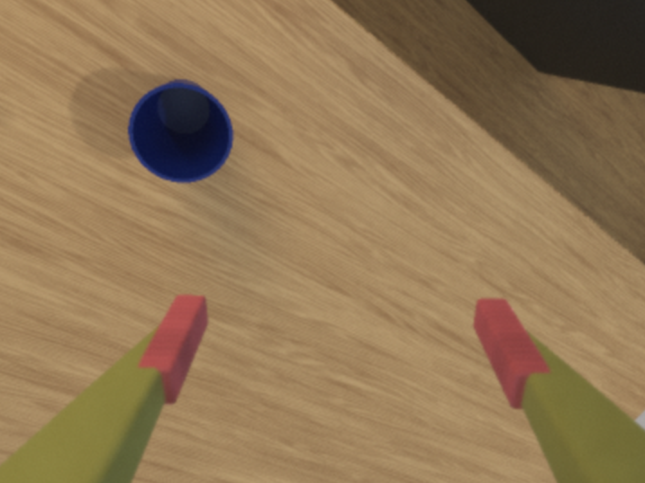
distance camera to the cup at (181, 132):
441 mm
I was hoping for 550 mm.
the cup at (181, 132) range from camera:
441 mm
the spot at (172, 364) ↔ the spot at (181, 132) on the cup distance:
373 mm
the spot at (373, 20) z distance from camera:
1271 mm
